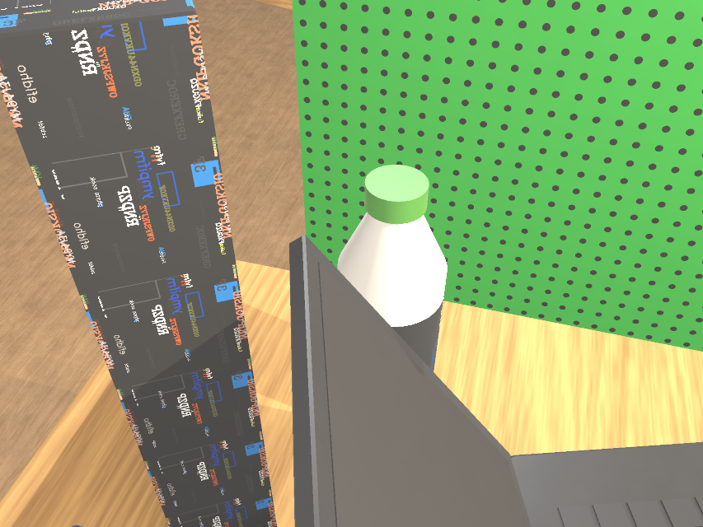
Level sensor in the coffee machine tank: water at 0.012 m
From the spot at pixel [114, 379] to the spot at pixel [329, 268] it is 0.093 m.
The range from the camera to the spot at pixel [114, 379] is 0.249 m.
